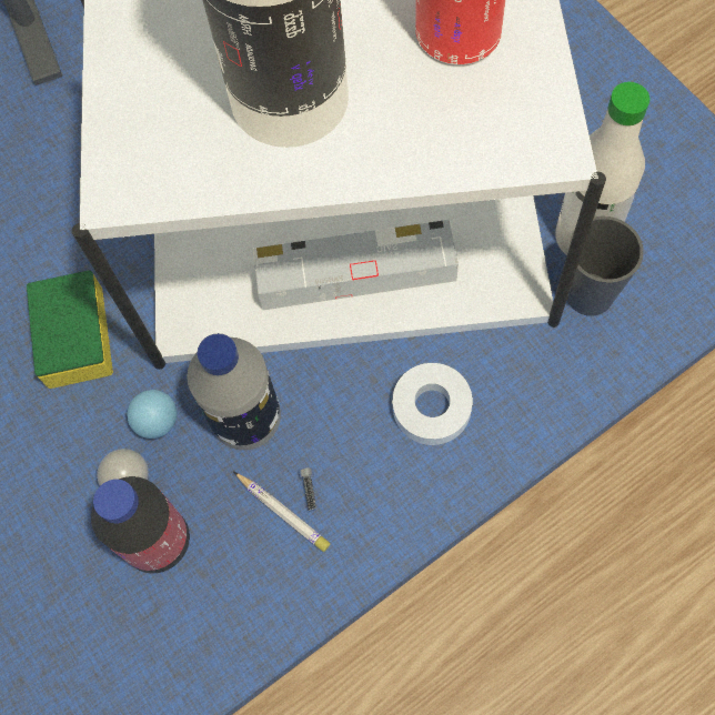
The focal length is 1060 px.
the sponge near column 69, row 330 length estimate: 9.8 cm
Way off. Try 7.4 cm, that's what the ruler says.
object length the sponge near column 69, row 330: 7.4 cm
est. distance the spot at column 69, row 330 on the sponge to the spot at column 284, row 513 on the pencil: 19.3 cm
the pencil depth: 68.7 cm
